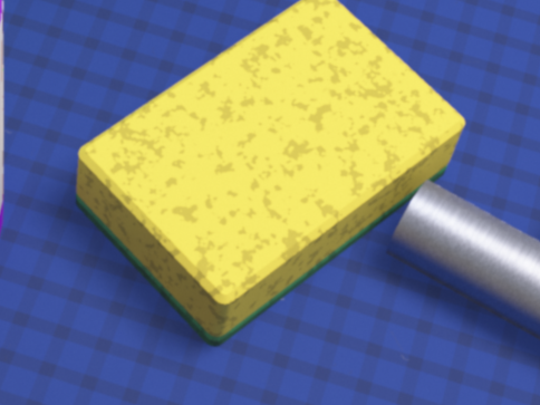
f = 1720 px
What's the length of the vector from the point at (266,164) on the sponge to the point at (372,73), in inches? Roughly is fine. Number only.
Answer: 2
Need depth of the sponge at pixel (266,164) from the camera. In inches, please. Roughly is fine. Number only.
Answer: 21
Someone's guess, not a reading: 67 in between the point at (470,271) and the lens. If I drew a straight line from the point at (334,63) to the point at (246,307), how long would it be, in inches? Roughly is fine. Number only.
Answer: 3
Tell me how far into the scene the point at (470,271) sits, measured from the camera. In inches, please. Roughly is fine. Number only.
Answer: 21
